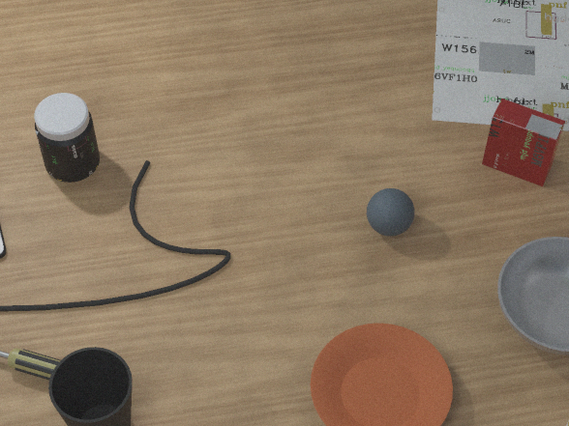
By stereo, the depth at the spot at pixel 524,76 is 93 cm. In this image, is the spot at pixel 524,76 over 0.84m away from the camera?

yes

